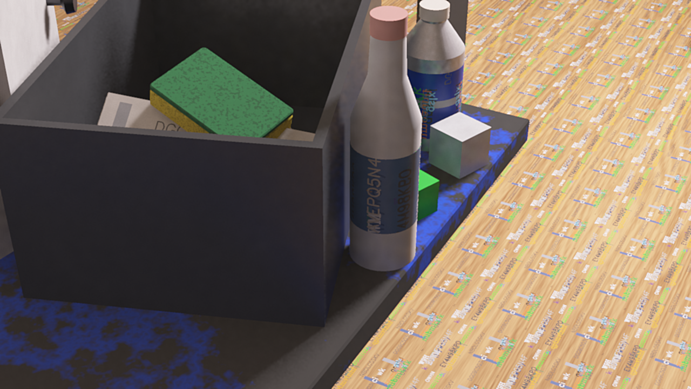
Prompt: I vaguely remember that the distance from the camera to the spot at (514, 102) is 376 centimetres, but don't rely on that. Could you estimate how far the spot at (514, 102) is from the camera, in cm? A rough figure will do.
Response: 293

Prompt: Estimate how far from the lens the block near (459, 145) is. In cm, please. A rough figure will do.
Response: 101

